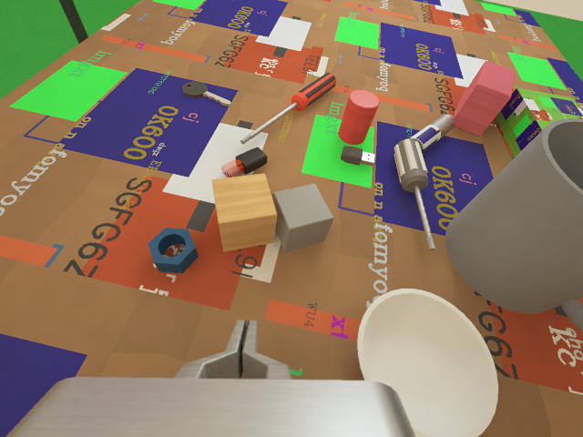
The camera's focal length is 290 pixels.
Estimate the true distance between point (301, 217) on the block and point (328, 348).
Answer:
8.1 cm
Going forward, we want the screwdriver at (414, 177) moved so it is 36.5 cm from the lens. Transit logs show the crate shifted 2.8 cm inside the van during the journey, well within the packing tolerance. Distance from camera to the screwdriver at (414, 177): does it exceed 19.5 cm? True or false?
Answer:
True
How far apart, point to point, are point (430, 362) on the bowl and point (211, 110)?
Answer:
27.6 cm
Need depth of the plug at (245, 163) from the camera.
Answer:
23.2 cm
